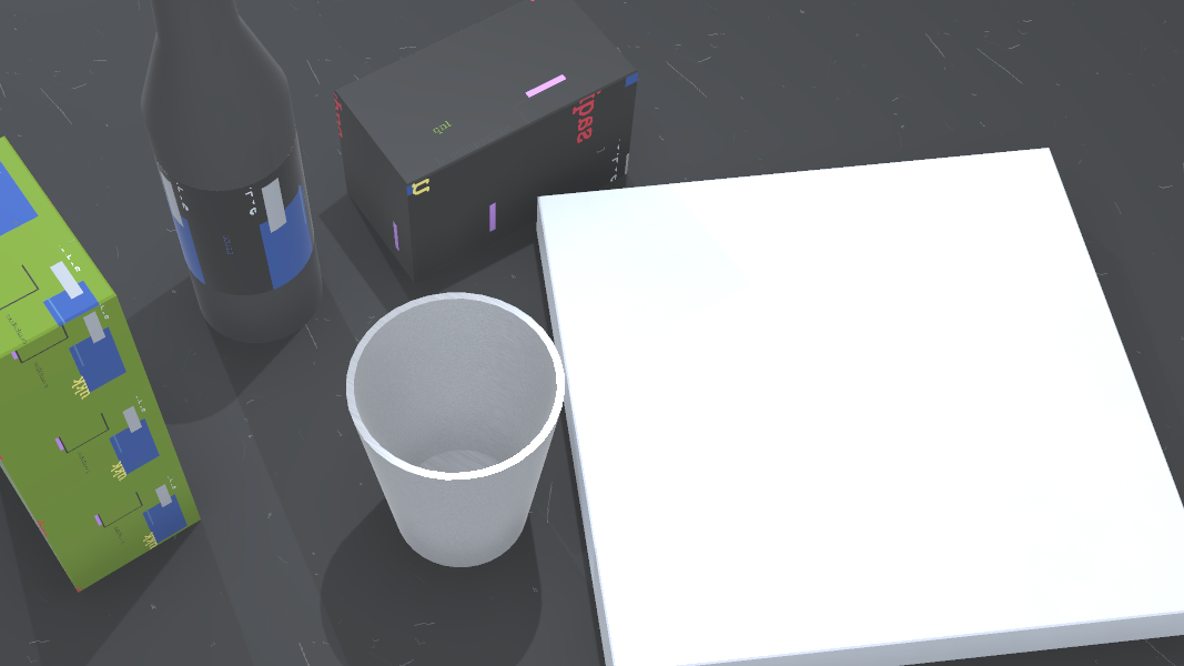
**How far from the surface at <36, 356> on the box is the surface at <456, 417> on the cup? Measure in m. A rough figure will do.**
Around 0.21 m.

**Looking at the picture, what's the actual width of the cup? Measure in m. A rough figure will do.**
0.08 m

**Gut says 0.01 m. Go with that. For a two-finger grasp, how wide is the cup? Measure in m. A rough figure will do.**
I'd estimate 0.08 m.

